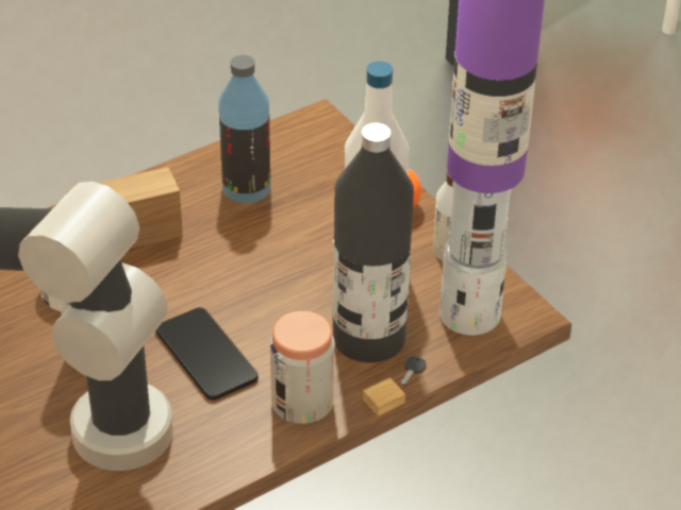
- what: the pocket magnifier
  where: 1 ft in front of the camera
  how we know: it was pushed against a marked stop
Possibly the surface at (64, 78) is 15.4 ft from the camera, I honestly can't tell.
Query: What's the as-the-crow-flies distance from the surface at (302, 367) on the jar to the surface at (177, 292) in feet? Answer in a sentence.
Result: The Euclidean distance from the surface at (302, 367) on the jar to the surface at (177, 292) measures 0.9 ft.
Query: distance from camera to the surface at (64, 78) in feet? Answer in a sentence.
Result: The distance between the lens and the surface at (64, 78) is 11.3 ft.
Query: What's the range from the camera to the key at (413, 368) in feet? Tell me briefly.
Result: The key at (413, 368) sits 6.4 ft from the camera.
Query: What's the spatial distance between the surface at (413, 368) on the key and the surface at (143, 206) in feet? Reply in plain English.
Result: Straight-line distance, the surface at (413, 368) on the key to the surface at (143, 206): 1.3 ft.
